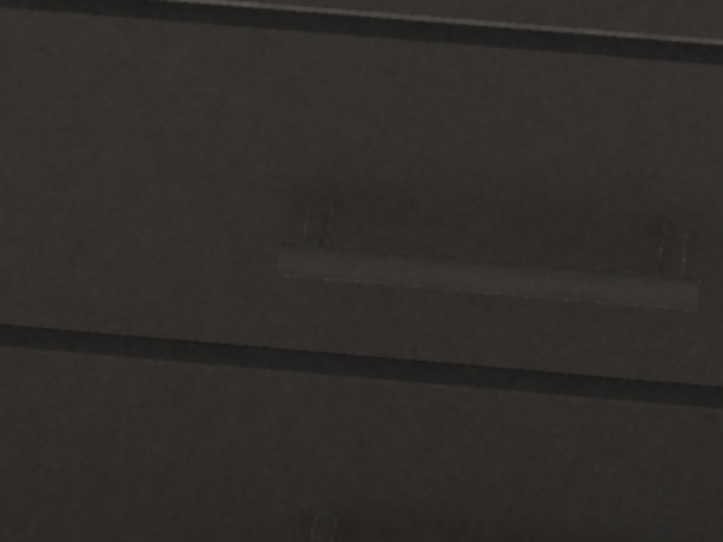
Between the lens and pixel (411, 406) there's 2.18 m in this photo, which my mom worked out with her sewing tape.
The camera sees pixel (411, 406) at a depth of 2.18 m.
